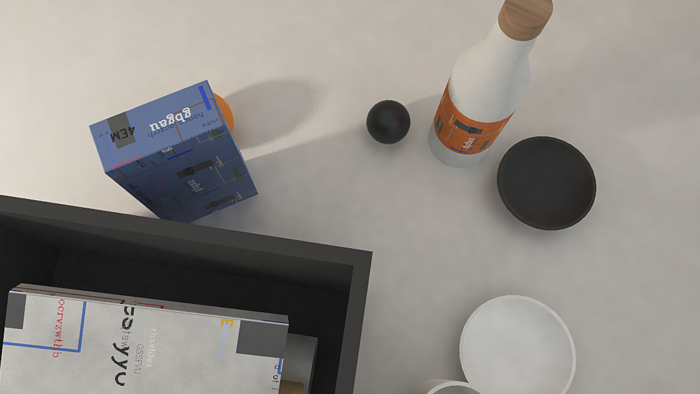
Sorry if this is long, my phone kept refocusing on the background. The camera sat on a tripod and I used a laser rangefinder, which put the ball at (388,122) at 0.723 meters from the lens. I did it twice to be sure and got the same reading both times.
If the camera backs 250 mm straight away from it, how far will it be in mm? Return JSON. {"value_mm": 973}
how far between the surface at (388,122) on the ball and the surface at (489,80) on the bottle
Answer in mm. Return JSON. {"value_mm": 181}
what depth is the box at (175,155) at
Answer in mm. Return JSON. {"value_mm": 546}
